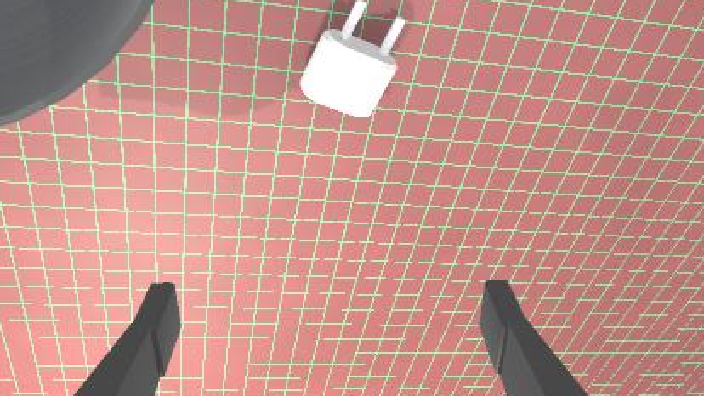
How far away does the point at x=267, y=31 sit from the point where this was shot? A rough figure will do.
It's 25 cm away.
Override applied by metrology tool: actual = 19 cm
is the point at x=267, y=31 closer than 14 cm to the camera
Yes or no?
no
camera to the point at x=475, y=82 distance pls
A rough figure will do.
Depth: 21 cm.
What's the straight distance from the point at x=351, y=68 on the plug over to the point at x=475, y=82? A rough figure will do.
5 cm
